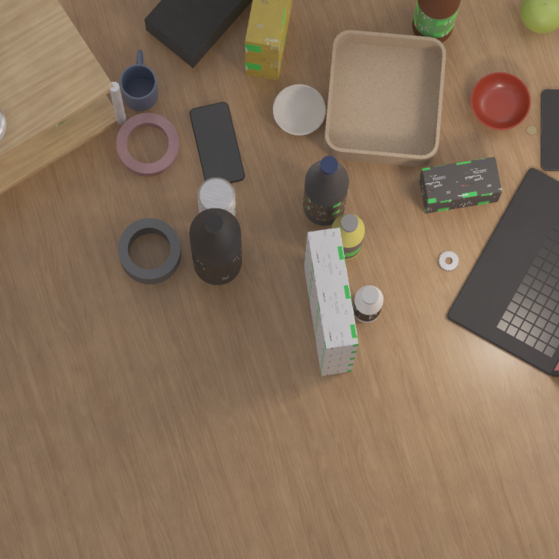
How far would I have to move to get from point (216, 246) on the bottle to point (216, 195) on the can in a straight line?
~0.18 meters
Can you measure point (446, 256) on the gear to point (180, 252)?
~0.48 meters
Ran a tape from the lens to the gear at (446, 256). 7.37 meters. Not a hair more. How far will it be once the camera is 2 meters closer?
5.37 meters
